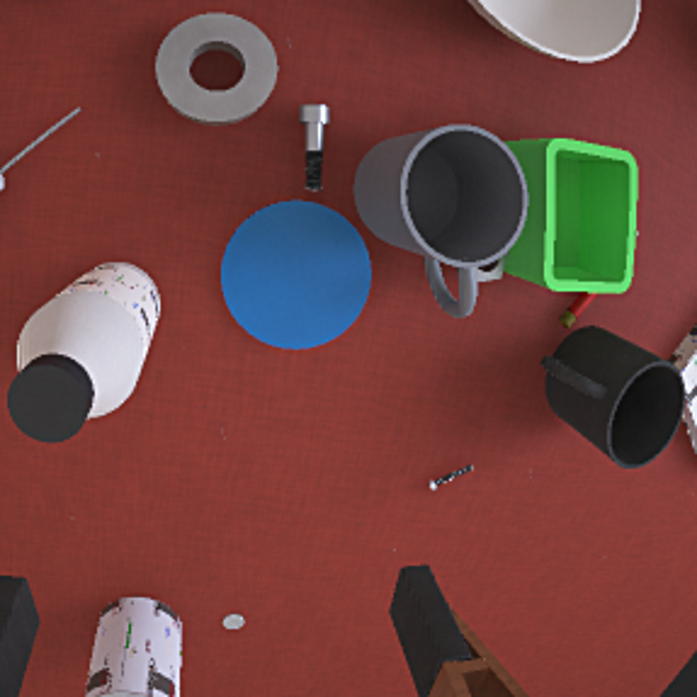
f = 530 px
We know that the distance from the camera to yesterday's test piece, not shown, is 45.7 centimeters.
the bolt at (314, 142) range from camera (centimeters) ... 30.2
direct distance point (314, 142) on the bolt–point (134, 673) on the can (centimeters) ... 37.5
